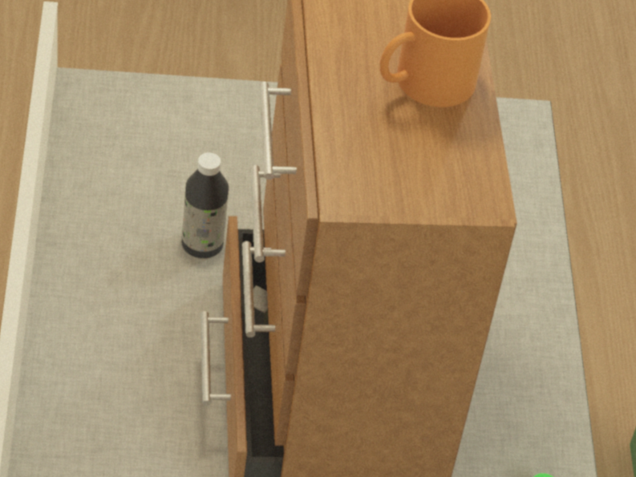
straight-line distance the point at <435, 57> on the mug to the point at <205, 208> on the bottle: 63 cm
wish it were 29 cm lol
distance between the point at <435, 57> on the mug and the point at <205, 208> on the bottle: 63 cm
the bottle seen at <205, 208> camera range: 267 cm
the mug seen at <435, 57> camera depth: 213 cm
